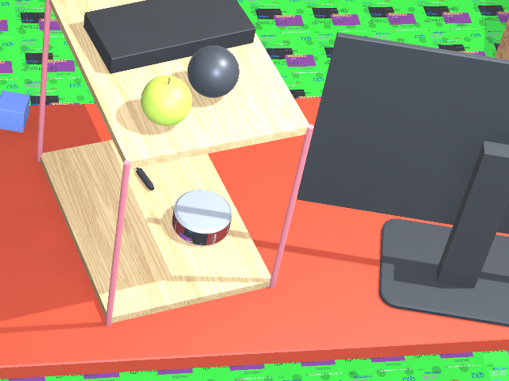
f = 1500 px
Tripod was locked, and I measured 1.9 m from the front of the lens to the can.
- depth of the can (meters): 1.9
